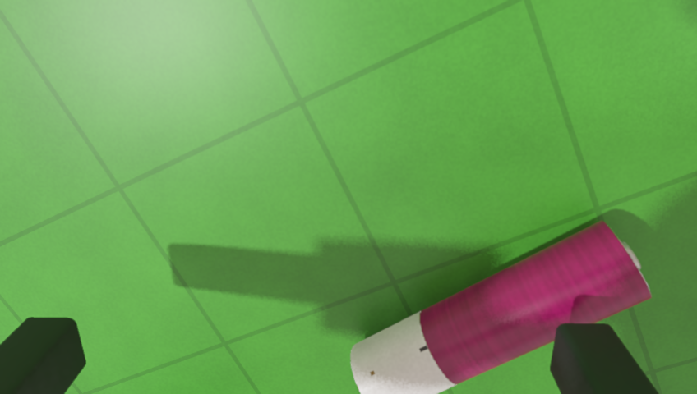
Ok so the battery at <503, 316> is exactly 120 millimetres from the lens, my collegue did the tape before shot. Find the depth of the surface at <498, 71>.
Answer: Approx. 116 millimetres
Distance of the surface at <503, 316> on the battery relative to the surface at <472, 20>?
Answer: Approx. 67 millimetres
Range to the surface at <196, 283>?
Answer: Approx. 145 millimetres
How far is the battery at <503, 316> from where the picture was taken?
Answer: 120 millimetres
